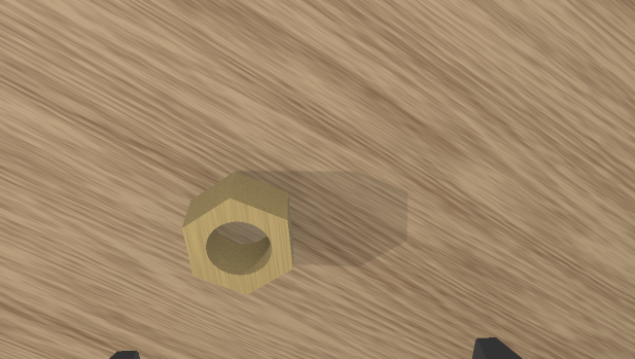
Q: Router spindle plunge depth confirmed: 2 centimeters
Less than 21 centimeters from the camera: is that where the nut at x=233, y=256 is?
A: yes
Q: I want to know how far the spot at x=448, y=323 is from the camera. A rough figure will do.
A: approximately 21 centimeters
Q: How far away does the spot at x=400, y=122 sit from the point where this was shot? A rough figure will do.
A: approximately 17 centimeters
